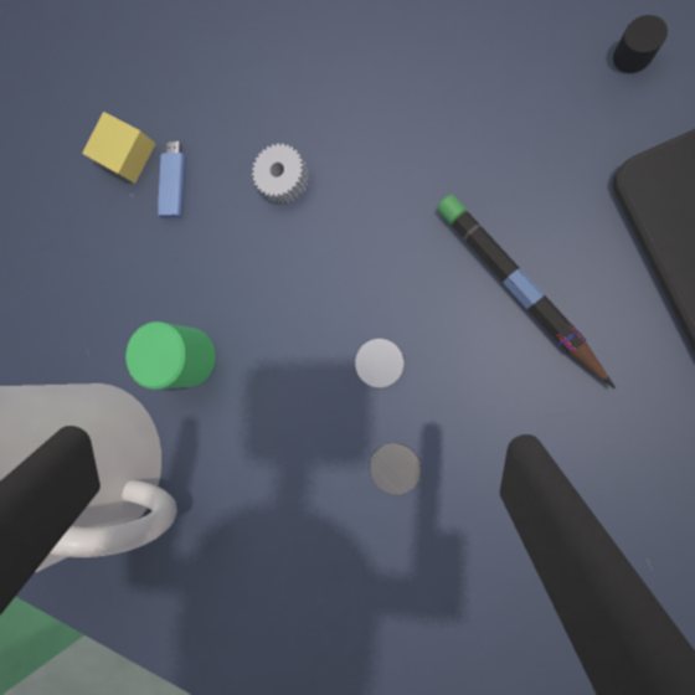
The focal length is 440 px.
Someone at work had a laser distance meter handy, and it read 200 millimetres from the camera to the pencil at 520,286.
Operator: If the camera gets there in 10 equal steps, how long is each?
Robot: 20 millimetres
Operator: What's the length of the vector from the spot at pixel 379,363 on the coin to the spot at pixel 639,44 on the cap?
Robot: 179 millimetres
